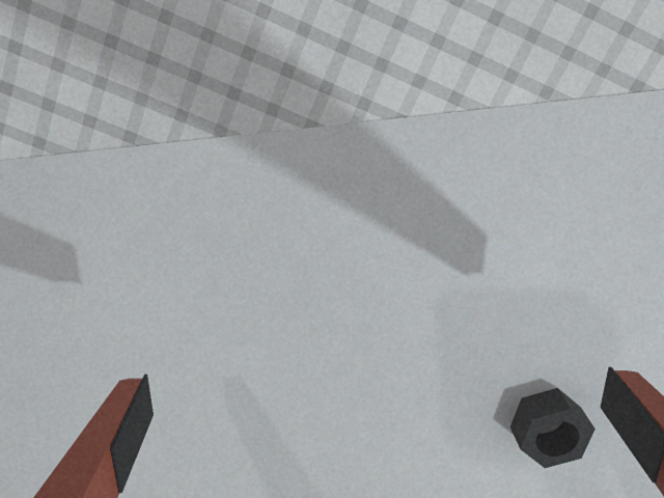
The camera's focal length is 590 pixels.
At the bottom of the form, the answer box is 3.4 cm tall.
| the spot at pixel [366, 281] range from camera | 13.3 cm |
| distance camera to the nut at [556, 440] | 14.8 cm |
